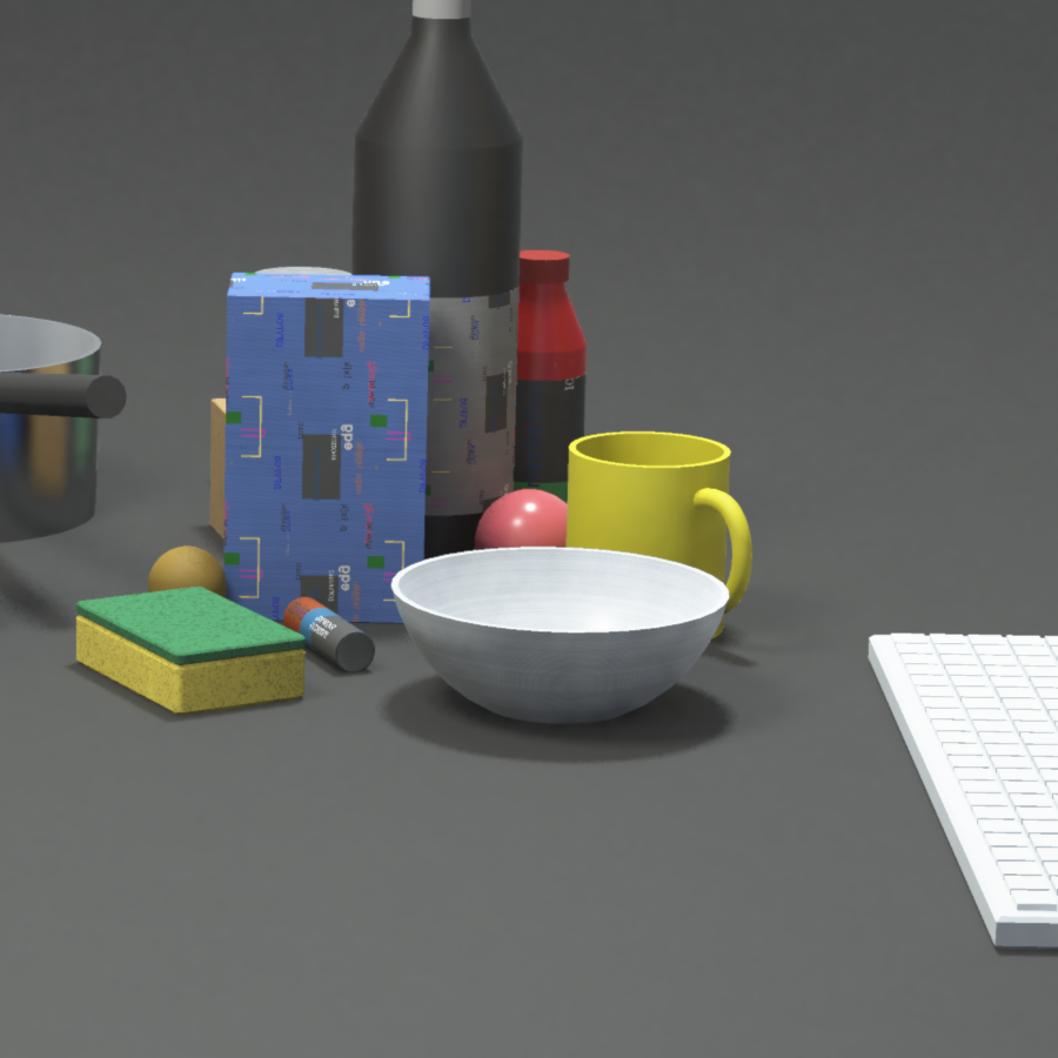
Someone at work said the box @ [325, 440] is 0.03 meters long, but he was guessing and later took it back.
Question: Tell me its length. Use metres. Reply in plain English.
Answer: Roughly 0.17 meters.

